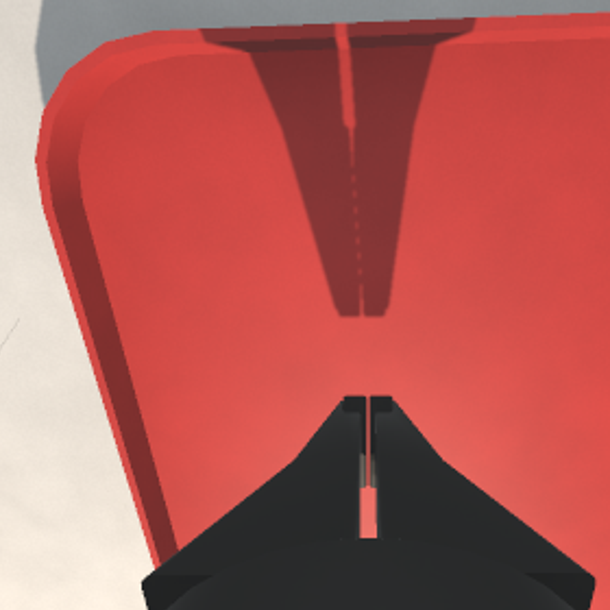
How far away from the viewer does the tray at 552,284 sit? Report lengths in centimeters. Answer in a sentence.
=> The depth is 12.4 centimetres.
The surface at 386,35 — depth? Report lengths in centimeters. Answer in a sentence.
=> It's roughly 10.2 centimetres from the lens.
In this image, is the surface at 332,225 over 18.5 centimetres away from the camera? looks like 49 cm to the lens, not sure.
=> no
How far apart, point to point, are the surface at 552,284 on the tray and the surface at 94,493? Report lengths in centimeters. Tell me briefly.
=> Estimated: 17.2 centimetres.
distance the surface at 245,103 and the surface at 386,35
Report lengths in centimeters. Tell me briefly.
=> 3.8 centimetres
